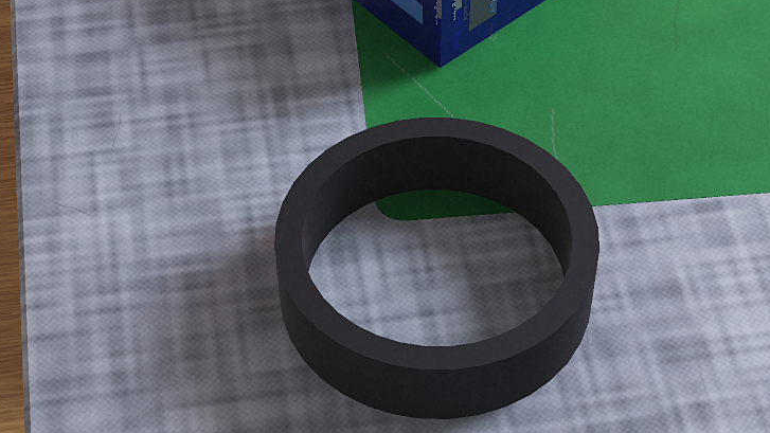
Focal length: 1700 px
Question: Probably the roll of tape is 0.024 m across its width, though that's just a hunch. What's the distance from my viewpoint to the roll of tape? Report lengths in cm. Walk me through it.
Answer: True span ≈ 8.9 cm
Endpoints: (276, 268), (596, 268)
Span in the image = 596 - 276 = 320 px
Distance = focal length · true span / span in the image = 1700 · 8.9 / 320 = 47.3 cm
